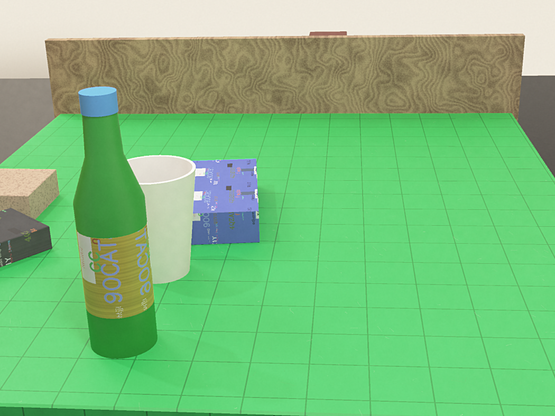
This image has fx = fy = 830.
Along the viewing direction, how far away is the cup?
81.9 cm.
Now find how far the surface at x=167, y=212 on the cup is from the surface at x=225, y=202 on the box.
14.2 cm.
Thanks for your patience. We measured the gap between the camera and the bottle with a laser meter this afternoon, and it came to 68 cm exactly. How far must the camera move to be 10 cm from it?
58 cm.
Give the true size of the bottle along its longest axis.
23.5 cm.
